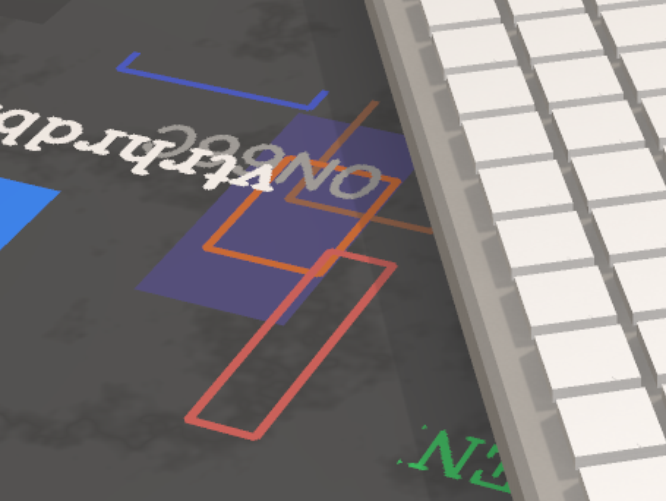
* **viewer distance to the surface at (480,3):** 55.5 centimeters
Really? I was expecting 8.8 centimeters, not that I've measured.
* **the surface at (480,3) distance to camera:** 55.5 centimeters
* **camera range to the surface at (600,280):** 46.4 centimeters
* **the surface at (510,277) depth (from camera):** 47.2 centimeters
